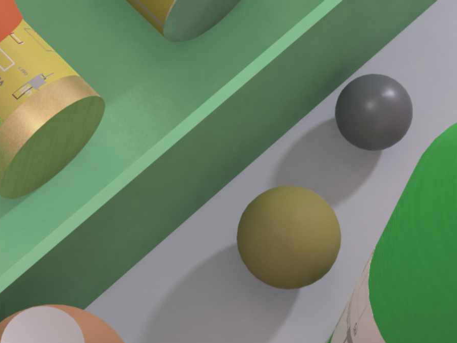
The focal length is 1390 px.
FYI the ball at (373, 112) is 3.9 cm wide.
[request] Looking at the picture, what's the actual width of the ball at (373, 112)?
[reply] 3.9 cm
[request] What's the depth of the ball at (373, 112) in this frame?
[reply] 70.2 cm
